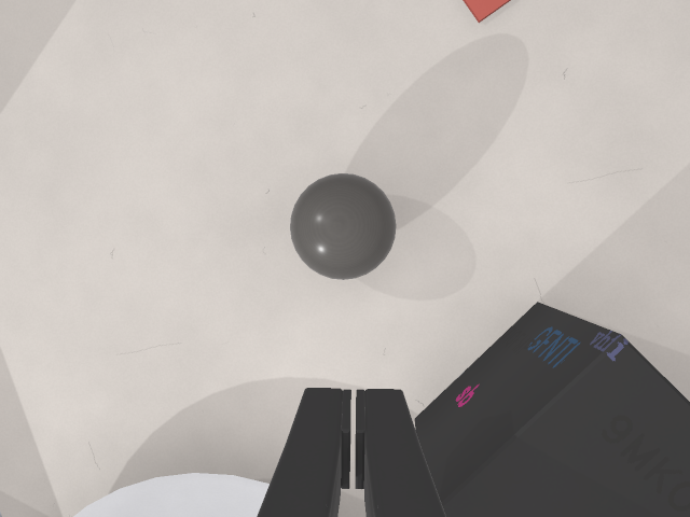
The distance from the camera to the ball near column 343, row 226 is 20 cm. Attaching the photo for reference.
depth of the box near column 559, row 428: 15 cm
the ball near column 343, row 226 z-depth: 20 cm
